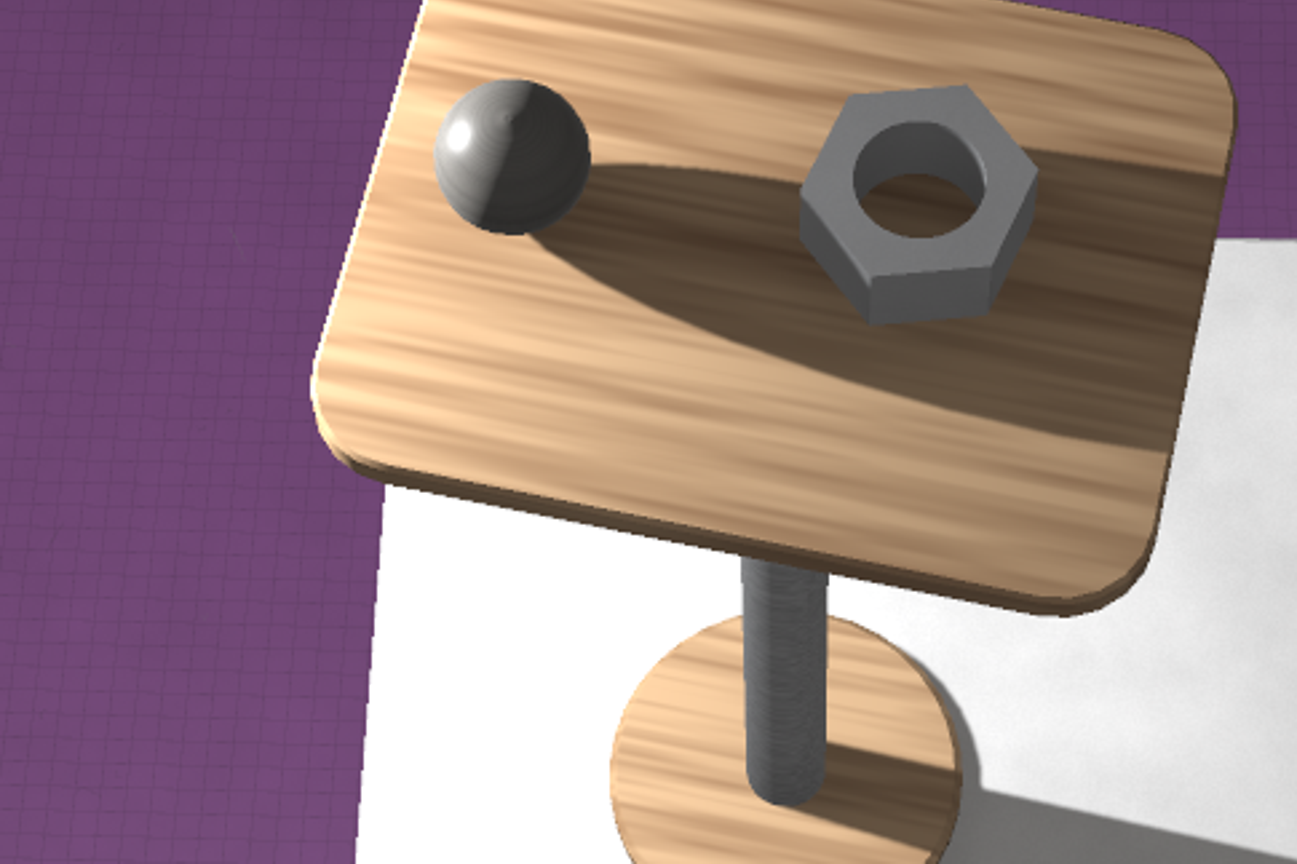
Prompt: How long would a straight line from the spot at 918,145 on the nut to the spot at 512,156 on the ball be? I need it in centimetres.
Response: 7.8

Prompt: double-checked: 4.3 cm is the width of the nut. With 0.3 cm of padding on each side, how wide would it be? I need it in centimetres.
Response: 4.9

